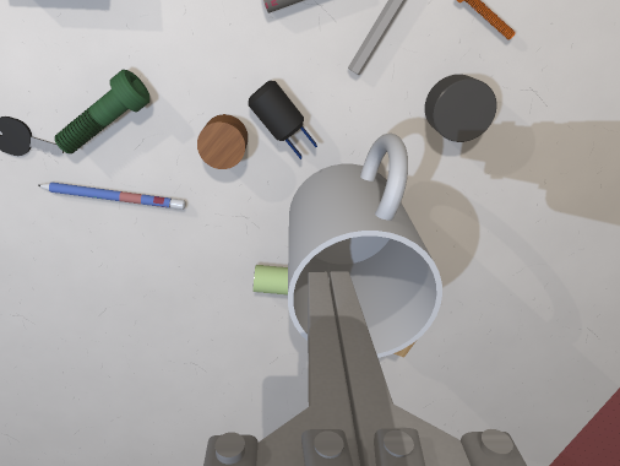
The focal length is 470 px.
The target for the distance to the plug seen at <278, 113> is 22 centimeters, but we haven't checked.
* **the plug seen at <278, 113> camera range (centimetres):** 29
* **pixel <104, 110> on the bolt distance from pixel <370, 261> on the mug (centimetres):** 21
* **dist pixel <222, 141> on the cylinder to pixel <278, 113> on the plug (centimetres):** 4
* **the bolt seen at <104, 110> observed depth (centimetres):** 29
